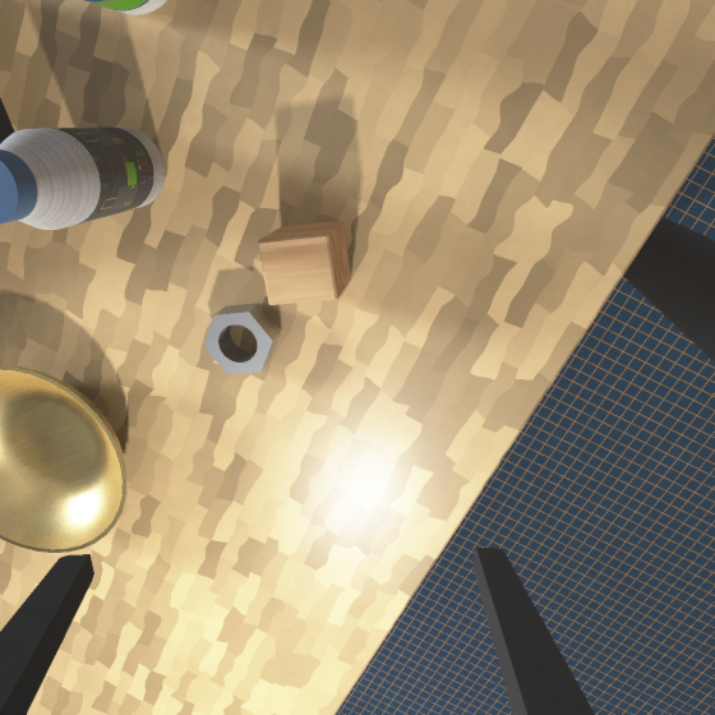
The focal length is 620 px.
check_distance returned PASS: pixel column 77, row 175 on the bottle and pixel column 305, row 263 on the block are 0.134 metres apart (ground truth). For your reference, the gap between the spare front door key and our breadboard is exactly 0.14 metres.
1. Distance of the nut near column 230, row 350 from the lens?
0.458 metres
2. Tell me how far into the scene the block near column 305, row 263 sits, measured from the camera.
0.38 metres
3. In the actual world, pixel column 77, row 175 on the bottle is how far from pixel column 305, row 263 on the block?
0.134 metres
